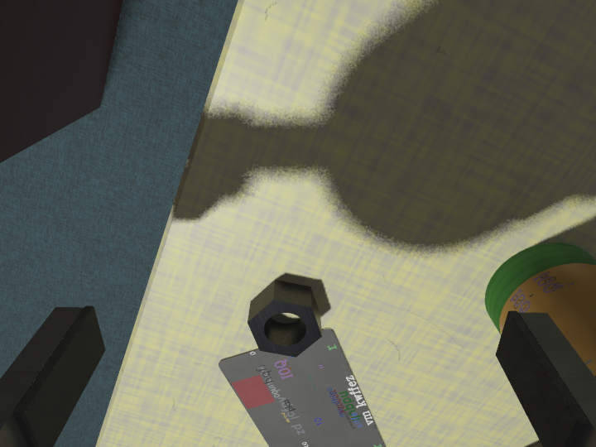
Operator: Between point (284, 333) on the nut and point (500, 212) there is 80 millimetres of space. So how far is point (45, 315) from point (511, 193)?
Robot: It comes to 987 millimetres.
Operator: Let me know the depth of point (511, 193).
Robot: 134 millimetres.
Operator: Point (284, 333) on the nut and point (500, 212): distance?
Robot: According to the information above, 80 millimetres.
